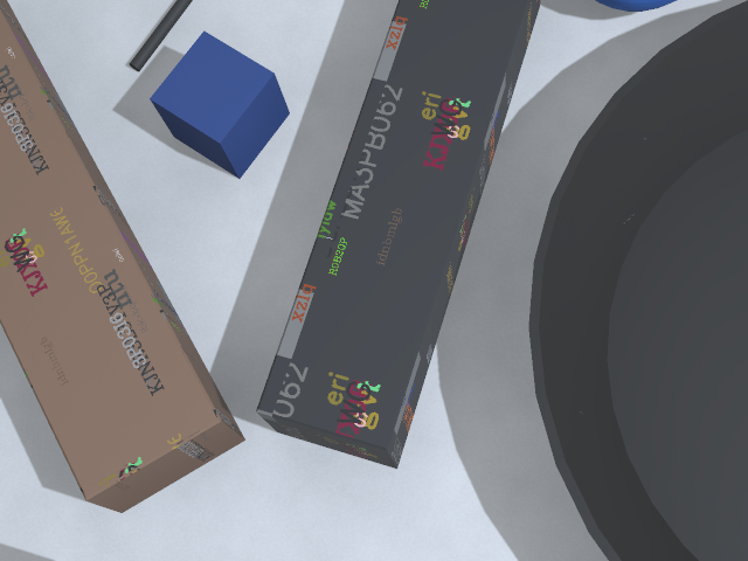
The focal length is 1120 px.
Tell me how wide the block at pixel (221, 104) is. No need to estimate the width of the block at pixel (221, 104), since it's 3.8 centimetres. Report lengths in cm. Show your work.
Actual span = 3.8 cm (as stated)
Answer: 3.8 cm
